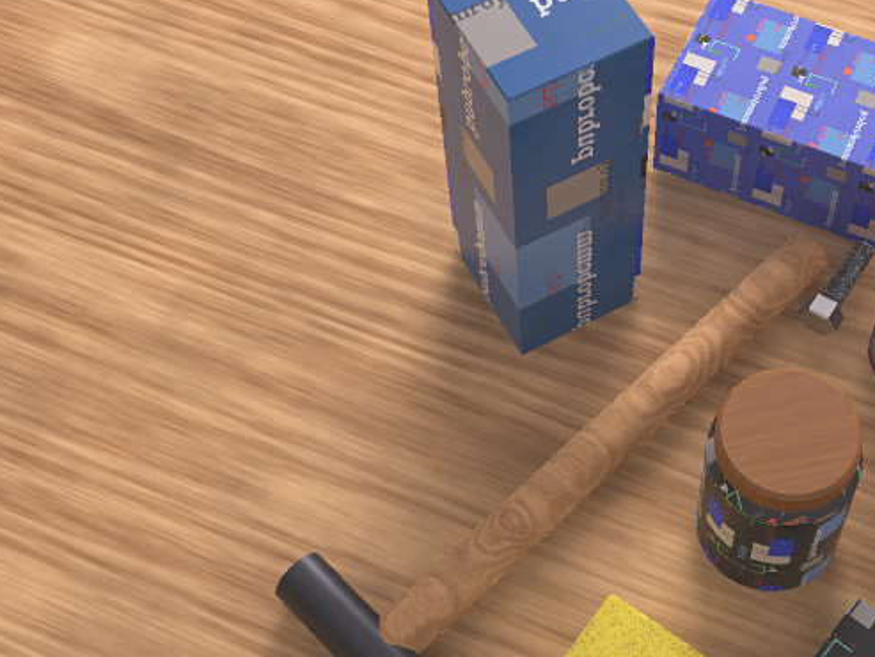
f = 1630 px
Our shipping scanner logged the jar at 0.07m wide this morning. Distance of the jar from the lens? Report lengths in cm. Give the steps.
Real span ≈ 7.0 cm (as stated)
Edges: (702, 467), (855, 492)
Span in pixels = √((855 - 702)² + (492 - 467)²) = 155 px
Distance = focal length × real span / span in pixels = 1630 × 7.0 / 155 = 73.6 cm
